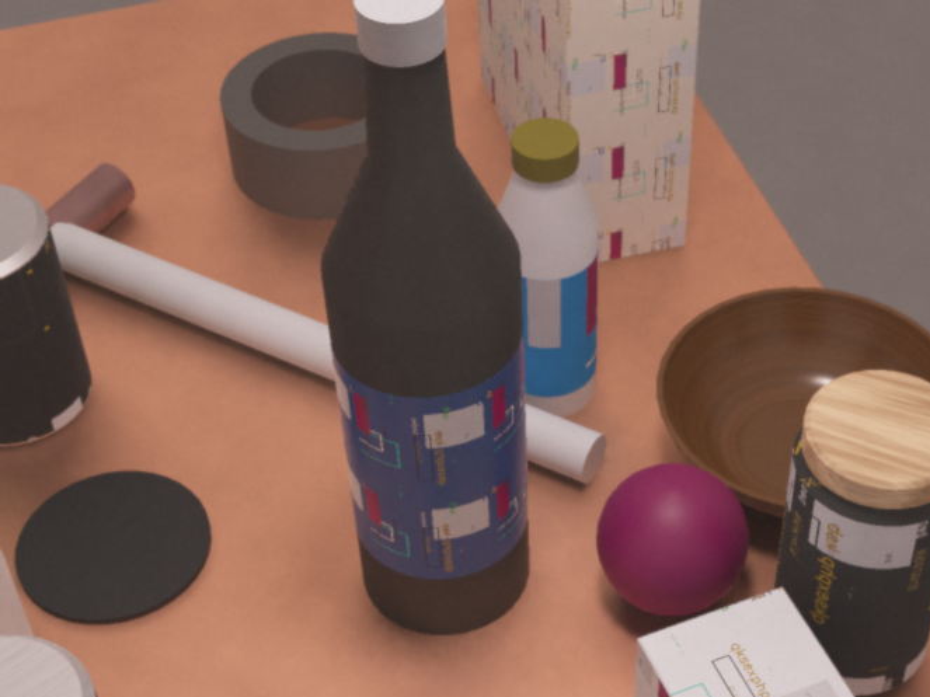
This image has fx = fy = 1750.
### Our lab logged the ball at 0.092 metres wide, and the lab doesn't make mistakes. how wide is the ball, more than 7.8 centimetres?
Yes.

